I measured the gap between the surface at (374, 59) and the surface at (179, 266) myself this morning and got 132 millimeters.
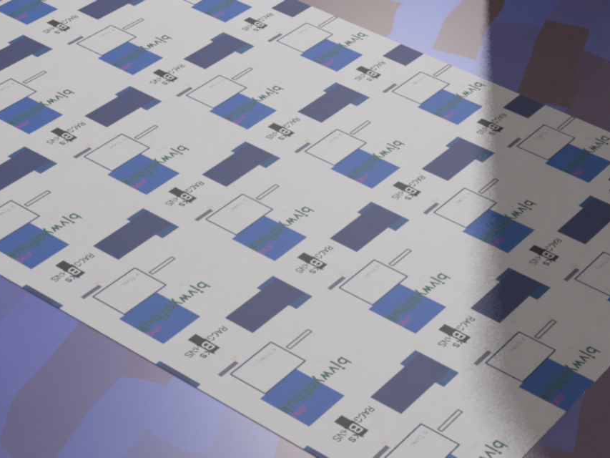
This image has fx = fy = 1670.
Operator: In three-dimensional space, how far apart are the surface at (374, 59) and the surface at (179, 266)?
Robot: I'll go with the given 132 millimeters.
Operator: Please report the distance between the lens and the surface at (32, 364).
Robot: It's 423 millimeters away.
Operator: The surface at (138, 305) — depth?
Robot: 444 millimeters from the camera.
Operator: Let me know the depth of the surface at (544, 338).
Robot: The camera is 444 millimeters from the surface at (544, 338).
